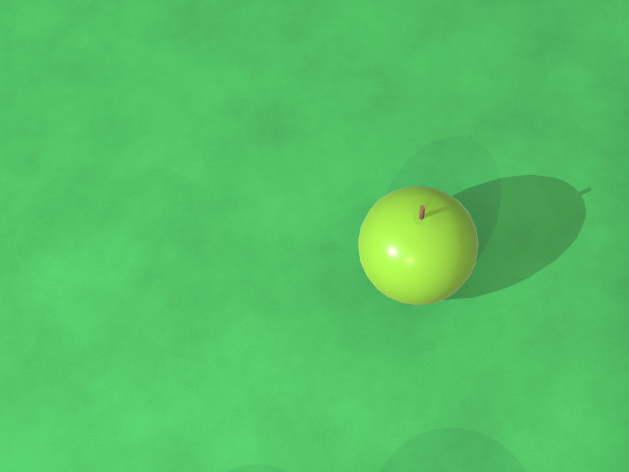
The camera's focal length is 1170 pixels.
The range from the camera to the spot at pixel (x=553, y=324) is 0.614 meters.
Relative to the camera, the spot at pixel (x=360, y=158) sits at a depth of 0.668 meters.
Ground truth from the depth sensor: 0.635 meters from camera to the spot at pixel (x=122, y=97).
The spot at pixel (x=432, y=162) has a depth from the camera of 0.61 meters.
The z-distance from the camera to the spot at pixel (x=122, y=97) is 0.635 meters.
